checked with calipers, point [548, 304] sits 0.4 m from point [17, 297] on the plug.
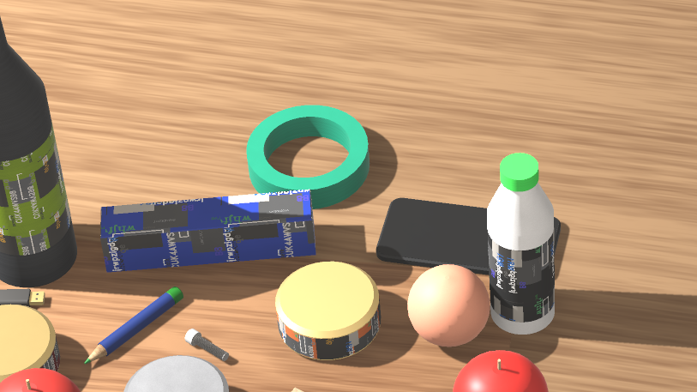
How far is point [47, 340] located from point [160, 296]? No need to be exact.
0.1 m

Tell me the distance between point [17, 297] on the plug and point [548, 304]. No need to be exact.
0.4 m

